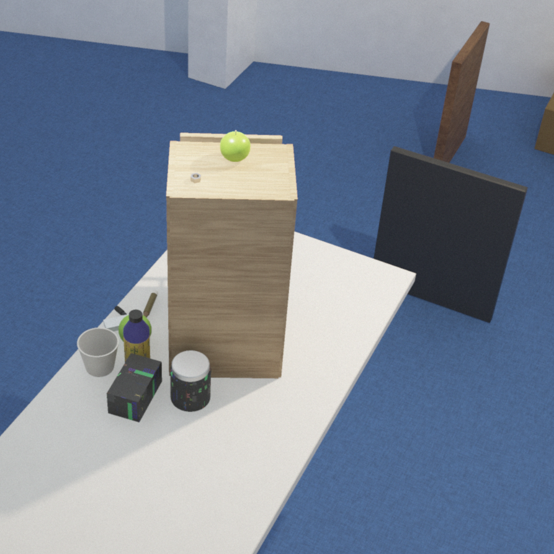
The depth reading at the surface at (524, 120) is 485 cm.
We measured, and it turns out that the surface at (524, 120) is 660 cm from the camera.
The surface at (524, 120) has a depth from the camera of 660 cm.
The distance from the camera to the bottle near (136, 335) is 308 cm.
